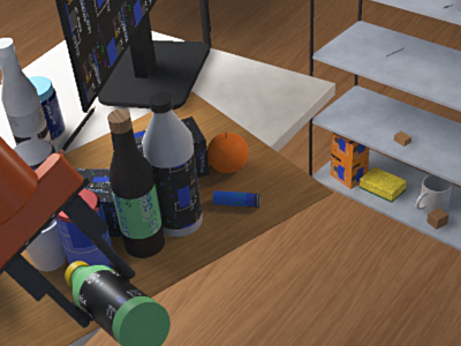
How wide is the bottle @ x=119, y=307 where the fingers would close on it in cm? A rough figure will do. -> 5 cm
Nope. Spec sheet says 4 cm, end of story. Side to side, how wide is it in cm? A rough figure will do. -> 4 cm
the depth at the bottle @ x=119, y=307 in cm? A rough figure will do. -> 54 cm
